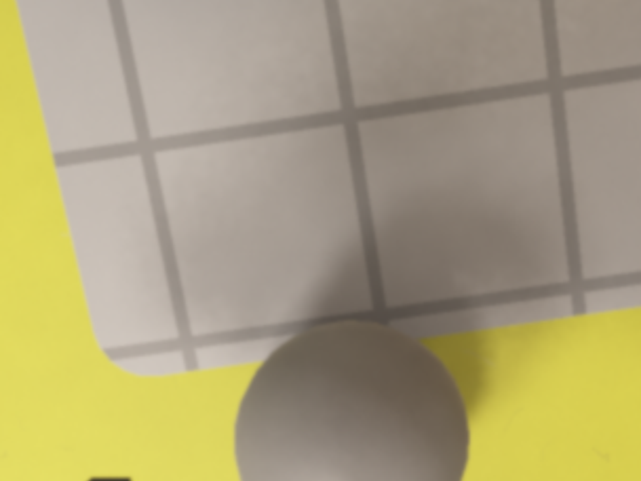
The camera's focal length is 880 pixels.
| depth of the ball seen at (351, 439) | 16 cm. |
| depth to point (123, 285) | 21 cm. |
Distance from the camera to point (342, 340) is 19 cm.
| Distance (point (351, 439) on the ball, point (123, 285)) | 8 cm. |
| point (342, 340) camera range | 19 cm. |
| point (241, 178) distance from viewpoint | 22 cm. |
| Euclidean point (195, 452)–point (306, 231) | 7 cm. |
